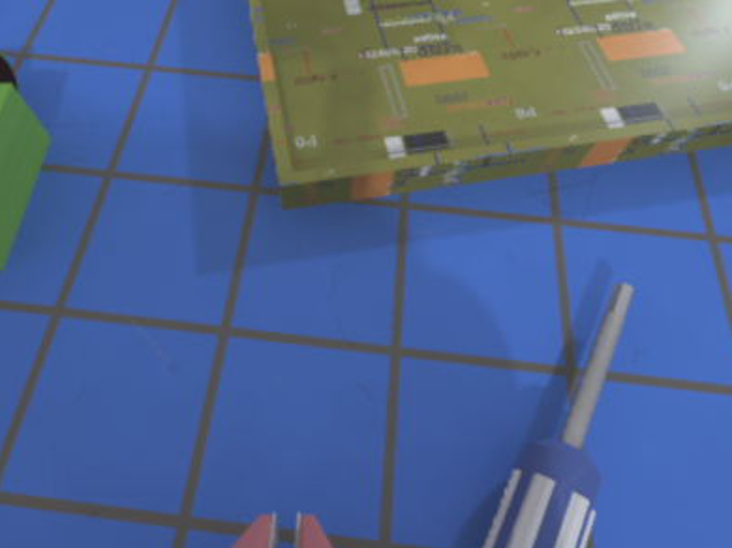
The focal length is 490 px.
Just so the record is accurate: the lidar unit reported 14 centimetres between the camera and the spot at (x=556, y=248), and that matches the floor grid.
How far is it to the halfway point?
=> That would be 7 centimetres.
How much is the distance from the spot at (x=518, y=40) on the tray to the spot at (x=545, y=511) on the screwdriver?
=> The Euclidean distance from the spot at (x=518, y=40) on the tray to the spot at (x=545, y=511) on the screwdriver measures 14.5 centimetres.
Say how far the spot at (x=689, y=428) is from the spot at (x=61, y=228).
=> Taking depth into account, the spot at (x=689, y=428) and the spot at (x=61, y=228) are 16.6 centimetres apart.
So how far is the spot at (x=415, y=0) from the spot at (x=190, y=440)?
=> In the real scene, the spot at (x=415, y=0) and the spot at (x=190, y=440) are separated by 16 centimetres, point to point.
